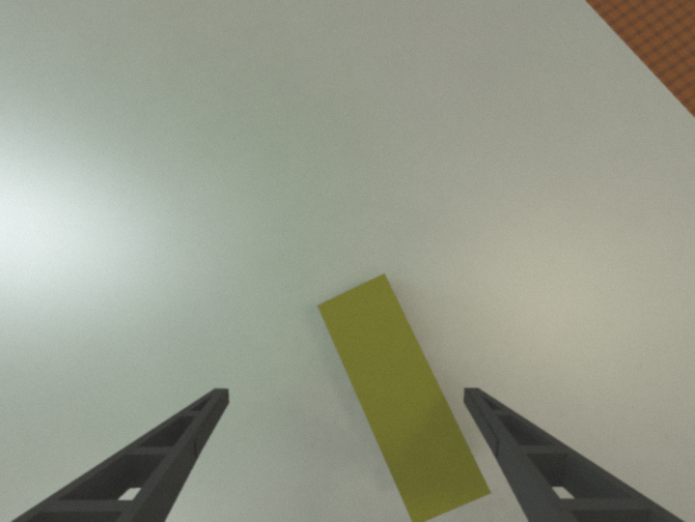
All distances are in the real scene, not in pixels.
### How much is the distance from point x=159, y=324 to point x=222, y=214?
0.074 m

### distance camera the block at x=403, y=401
0.157 m

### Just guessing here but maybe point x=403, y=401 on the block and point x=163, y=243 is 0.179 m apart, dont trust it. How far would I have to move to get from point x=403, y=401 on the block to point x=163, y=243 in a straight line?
0.166 m

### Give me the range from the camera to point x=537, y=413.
0.181 m

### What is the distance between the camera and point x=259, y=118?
0.226 m

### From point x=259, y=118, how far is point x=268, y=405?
0.168 m

